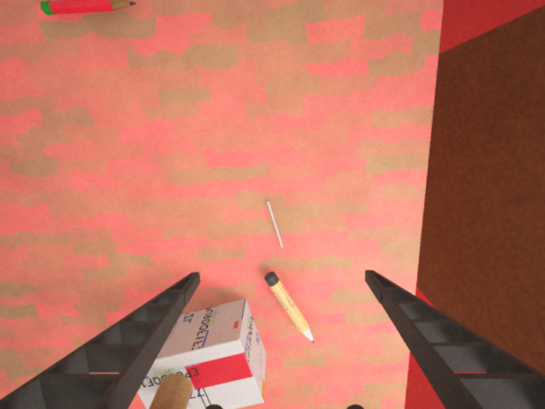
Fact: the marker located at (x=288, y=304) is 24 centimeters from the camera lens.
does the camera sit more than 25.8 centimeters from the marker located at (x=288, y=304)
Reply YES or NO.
NO
